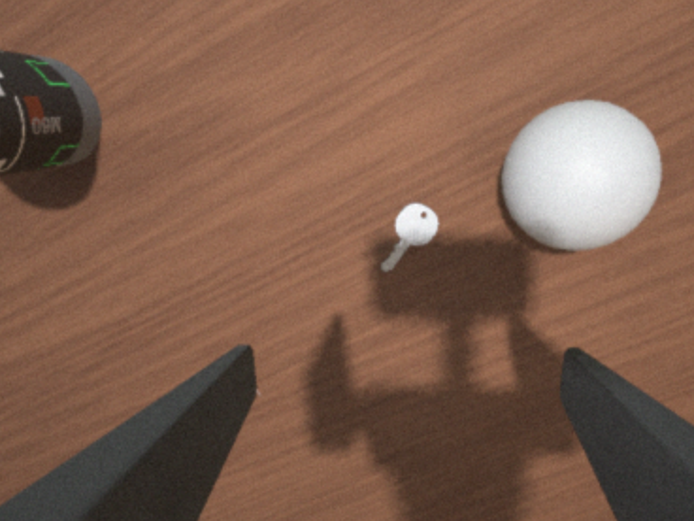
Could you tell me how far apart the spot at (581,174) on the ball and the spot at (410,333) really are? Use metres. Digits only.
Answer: 0.137
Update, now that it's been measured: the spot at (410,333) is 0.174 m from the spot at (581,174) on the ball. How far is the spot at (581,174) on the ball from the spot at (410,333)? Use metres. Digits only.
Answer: 0.174
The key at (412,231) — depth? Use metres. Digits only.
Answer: 0.314
